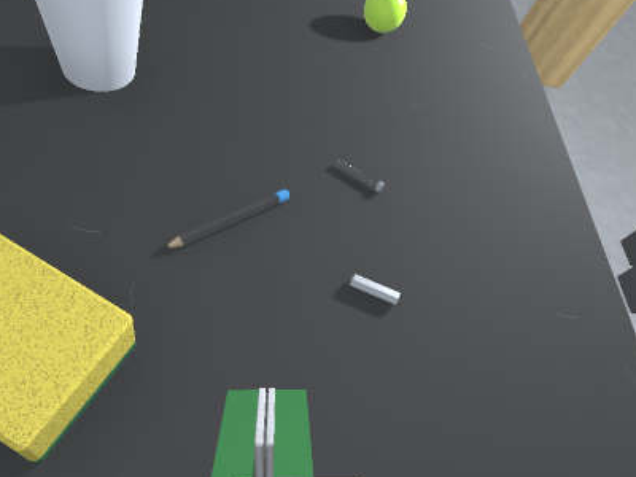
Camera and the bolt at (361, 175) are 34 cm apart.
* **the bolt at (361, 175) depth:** 34 cm.
